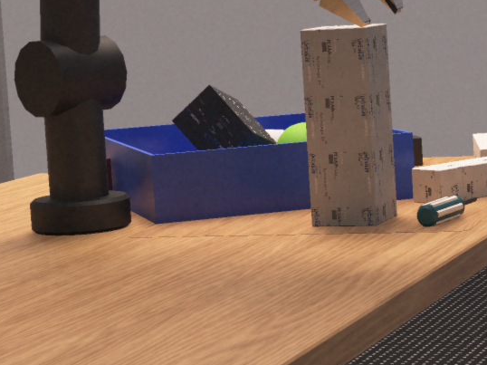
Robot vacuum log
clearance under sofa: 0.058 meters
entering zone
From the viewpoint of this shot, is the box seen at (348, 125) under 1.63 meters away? nope
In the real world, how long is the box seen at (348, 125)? around 0.21 meters
